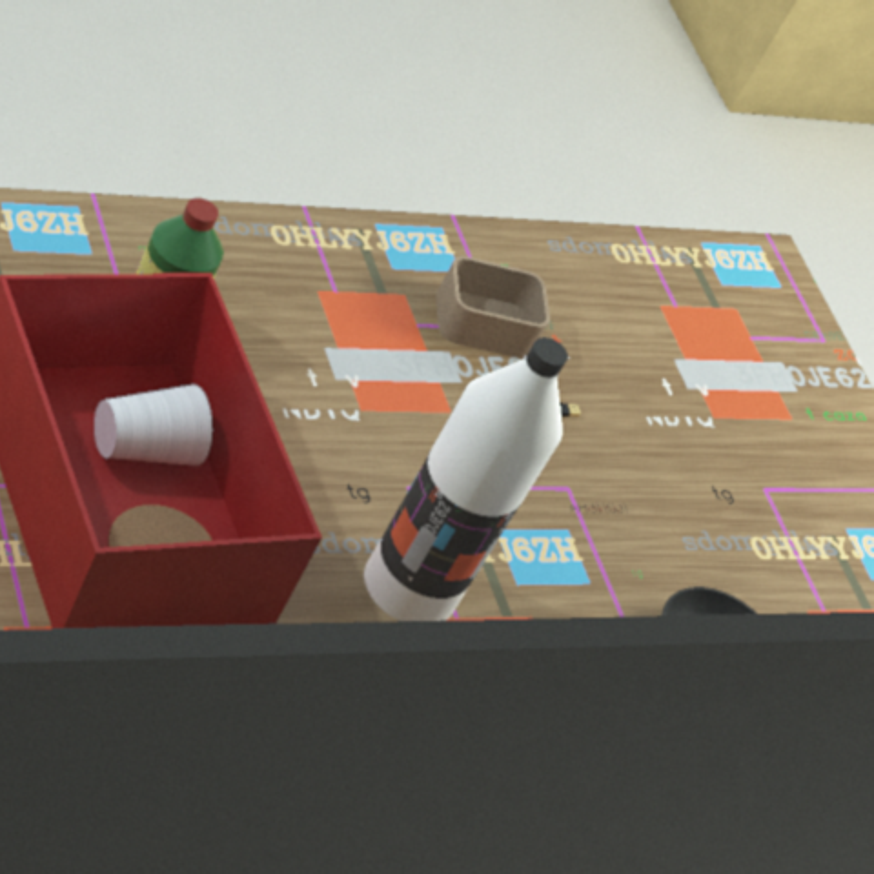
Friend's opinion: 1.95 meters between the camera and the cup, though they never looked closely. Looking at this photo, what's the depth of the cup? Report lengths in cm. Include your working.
True size: about 10.0 cm
Edges: (95, 426), (210, 426)
Apparent size = 210 - 95 = 115 px
Focal length: about 2360 px
Depth = focal length * true size / apparent size = 2360 * 10.0 / 115 = 205.2 cm
